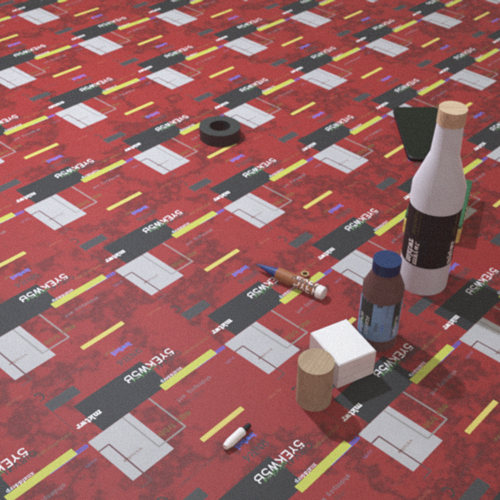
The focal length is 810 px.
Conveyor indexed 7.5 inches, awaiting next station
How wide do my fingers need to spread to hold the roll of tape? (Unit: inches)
2.4 inches
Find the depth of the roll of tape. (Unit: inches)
47.4 inches
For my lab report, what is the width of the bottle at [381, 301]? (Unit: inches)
1.7 inches
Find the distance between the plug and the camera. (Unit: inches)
30.7 inches
